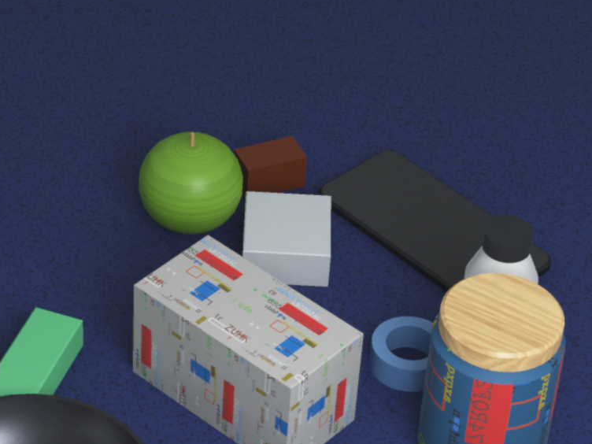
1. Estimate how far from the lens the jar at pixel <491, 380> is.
1.25 m
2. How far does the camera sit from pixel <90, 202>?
1.49 m
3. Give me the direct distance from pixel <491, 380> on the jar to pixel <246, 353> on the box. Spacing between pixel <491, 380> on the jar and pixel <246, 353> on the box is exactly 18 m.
About 0.15 m, going by the photo. Is 18 m a typo?
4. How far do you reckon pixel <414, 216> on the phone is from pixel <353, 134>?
0.11 m
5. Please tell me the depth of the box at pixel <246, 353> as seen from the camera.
1.28 m
